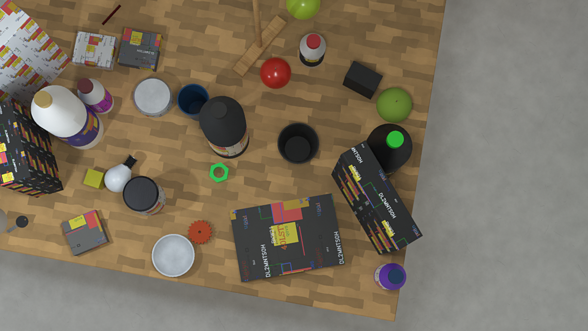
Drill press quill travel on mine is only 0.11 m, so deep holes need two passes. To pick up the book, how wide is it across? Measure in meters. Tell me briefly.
I'd say 0.15 m.
